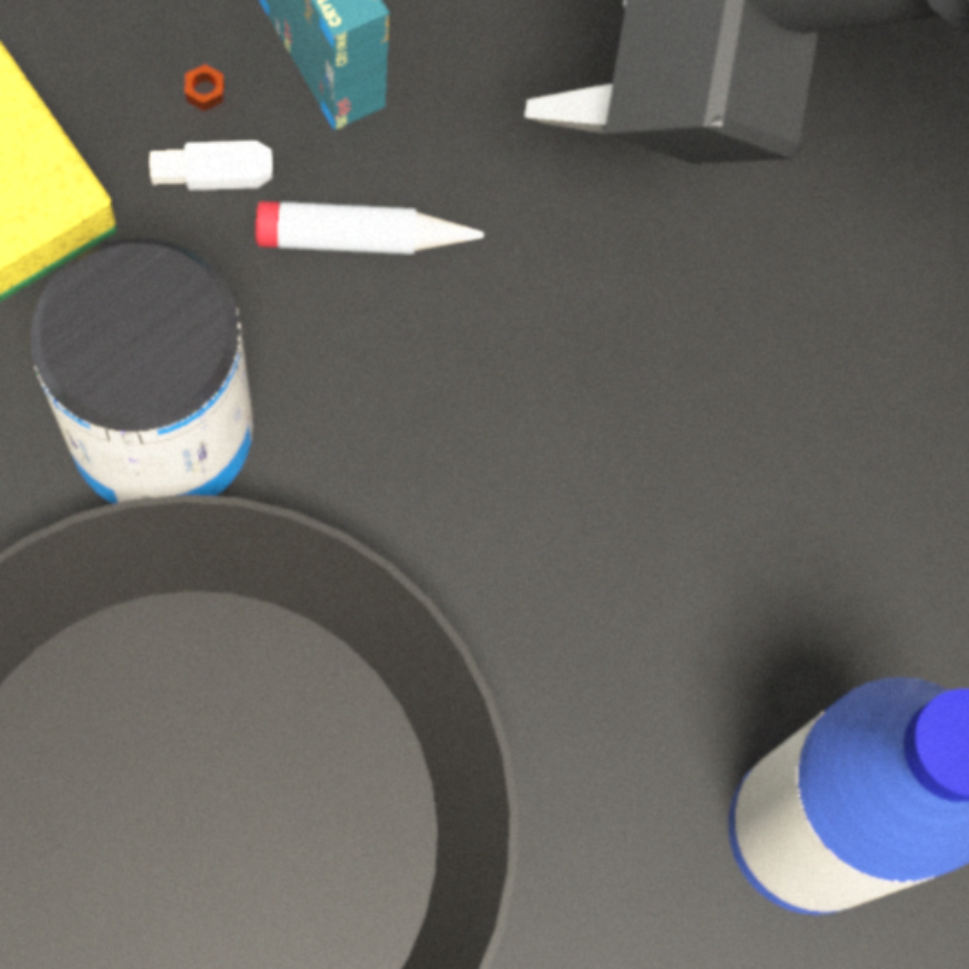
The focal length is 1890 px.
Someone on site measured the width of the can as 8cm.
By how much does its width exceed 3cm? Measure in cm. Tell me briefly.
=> That comes to 5cm.
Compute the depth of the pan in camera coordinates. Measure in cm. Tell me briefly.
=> It's 80cm away.
